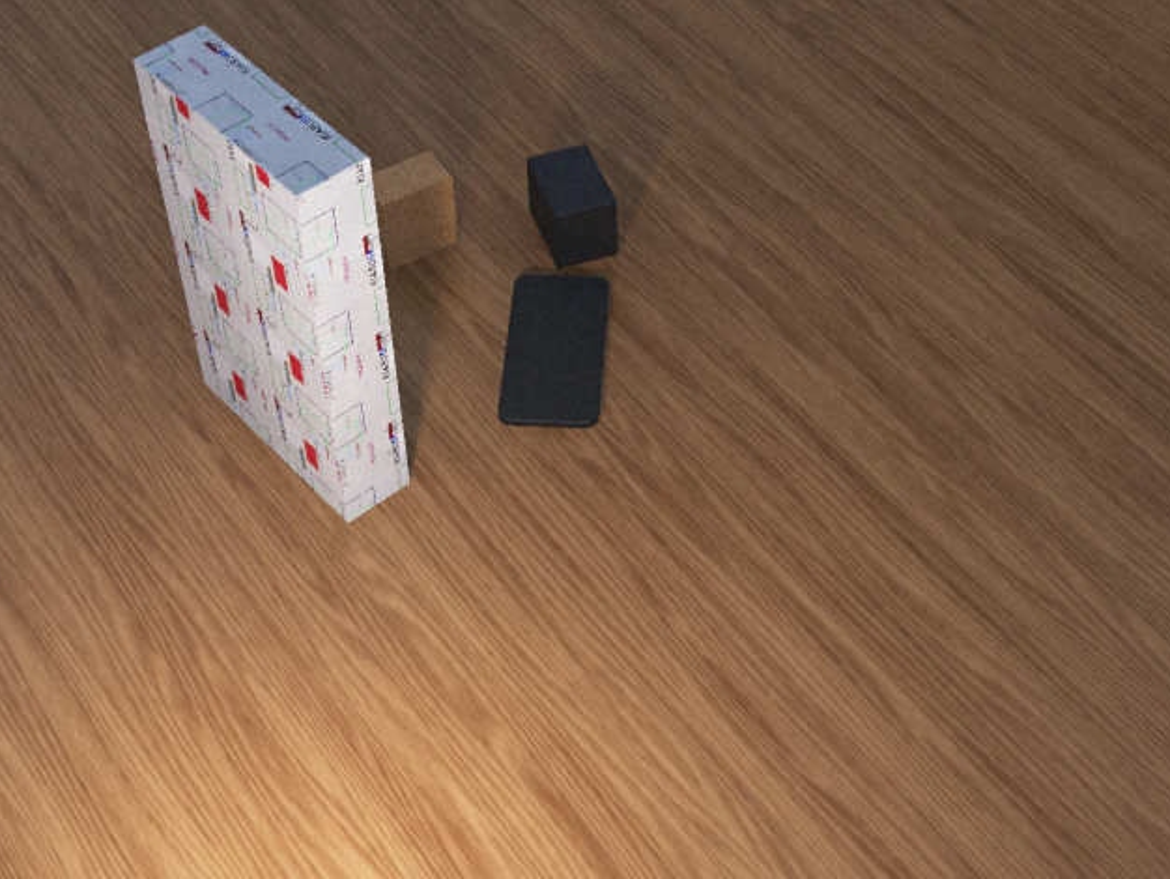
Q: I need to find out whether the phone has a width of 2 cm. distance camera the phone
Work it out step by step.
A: Actual size ≈ 7.5 cm
Edge pixels: (506, 347), (601, 355)
Size in the image = √((601 − 506)² + (355 − 347)²) = 95 px
Focal length ≈ 2050 px
Distance = focal length × actual size / size in the image = 2050 × 7.5 / 95 = 161.8 cm
